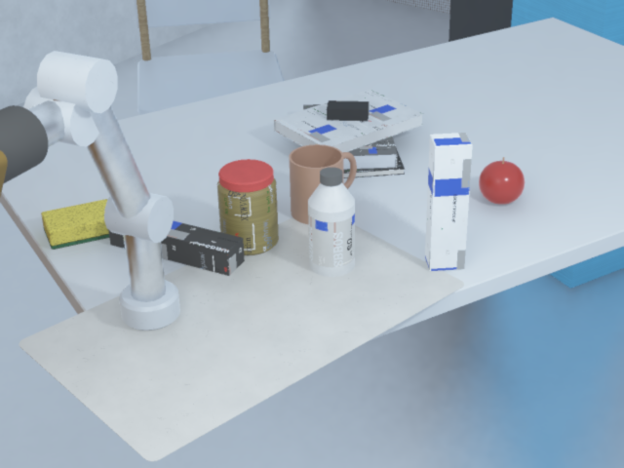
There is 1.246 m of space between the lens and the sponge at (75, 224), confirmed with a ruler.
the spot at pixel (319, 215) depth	1.147 m
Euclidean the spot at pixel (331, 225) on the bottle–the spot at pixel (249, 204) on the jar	0.103 m
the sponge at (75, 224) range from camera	1.246 m
